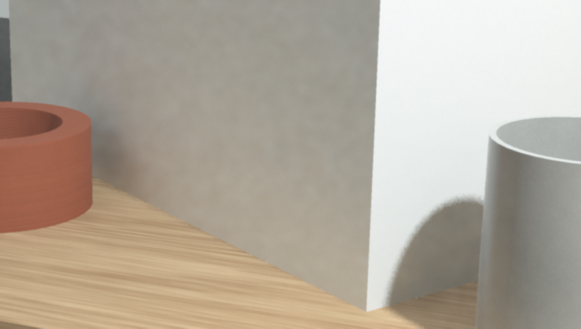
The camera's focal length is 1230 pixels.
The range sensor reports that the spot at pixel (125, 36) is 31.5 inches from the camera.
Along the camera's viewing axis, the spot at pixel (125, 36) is 31.5 inches out.
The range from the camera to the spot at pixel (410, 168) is 24.9 inches.
